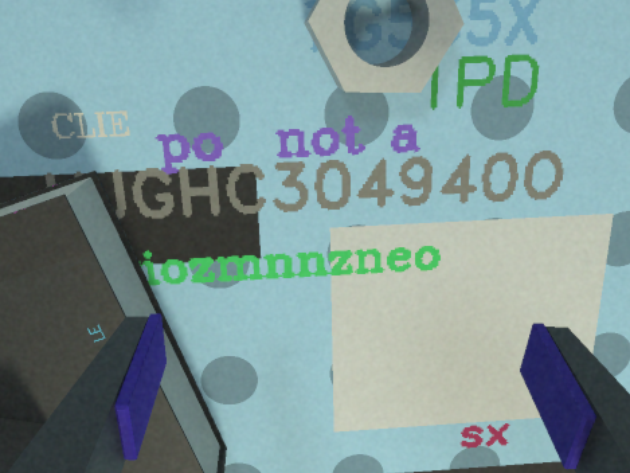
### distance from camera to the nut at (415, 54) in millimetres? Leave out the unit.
166

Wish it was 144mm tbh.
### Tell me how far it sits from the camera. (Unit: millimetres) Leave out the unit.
166

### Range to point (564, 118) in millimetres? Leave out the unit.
196

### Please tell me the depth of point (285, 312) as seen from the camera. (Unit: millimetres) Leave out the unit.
212

